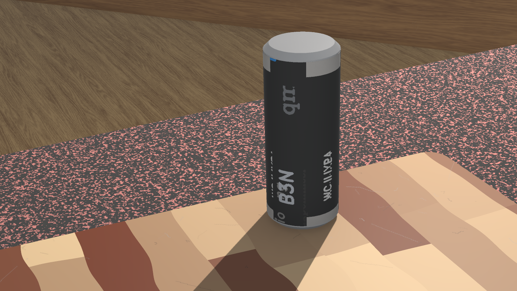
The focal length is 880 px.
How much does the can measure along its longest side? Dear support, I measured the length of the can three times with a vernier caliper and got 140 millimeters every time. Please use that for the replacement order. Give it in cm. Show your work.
True span = 14.0 cm, as given
There's nothing to calculate: the length is 14.0 cm.
